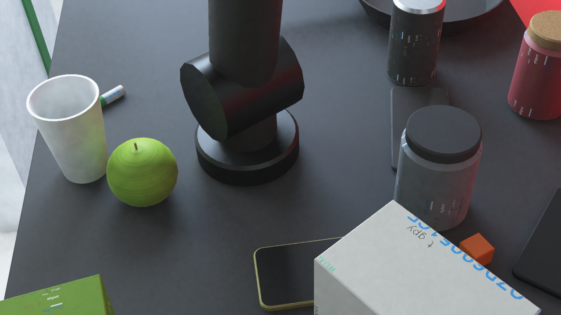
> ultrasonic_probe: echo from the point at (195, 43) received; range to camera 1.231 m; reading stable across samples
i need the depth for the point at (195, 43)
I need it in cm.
123.1 cm.
